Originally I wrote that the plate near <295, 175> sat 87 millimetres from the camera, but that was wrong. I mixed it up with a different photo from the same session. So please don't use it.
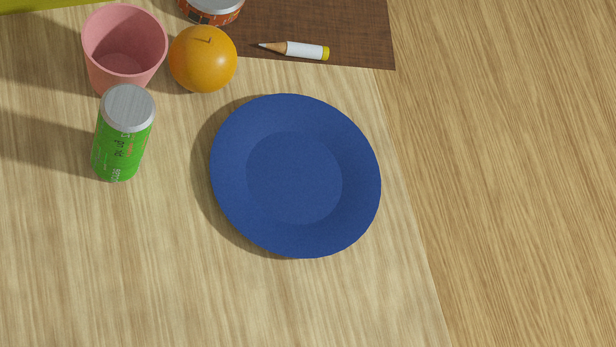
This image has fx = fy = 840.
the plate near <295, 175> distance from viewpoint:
974 millimetres.
